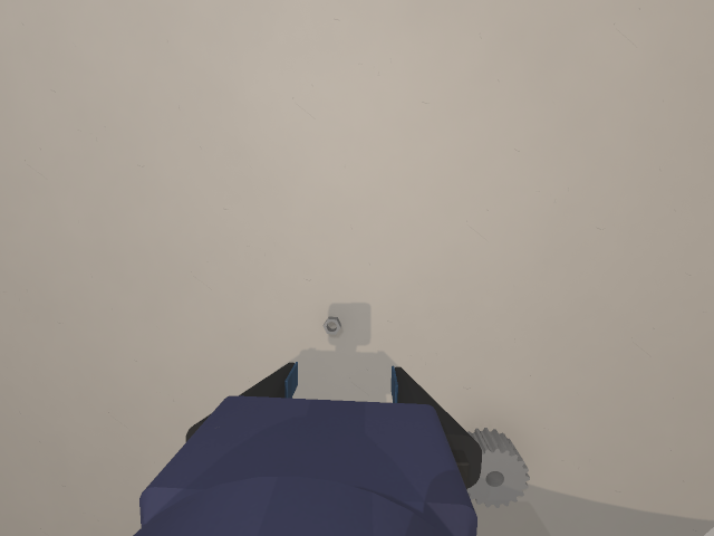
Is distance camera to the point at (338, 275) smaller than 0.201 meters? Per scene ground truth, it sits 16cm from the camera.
yes
